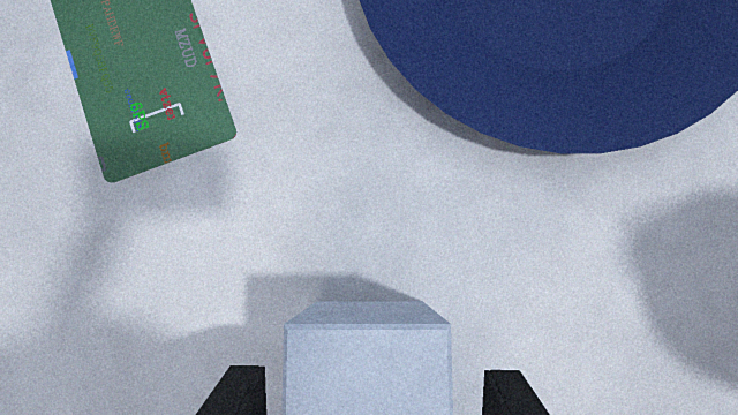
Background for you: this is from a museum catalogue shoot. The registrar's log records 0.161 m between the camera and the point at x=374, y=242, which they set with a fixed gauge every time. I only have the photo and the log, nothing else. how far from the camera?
0.161 m.
